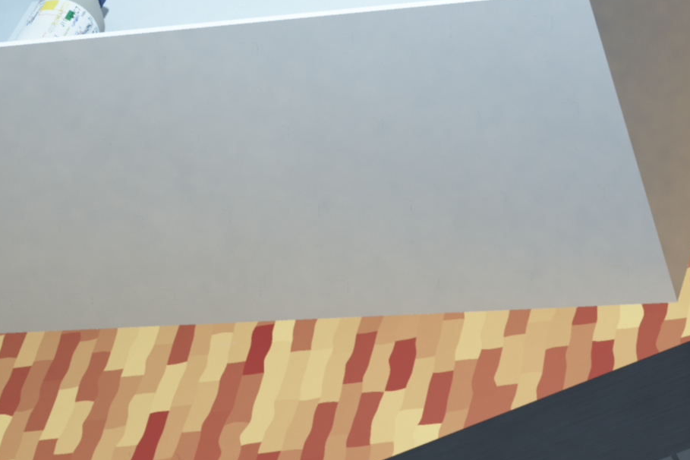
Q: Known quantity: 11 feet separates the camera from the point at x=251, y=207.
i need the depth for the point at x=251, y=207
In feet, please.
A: 11
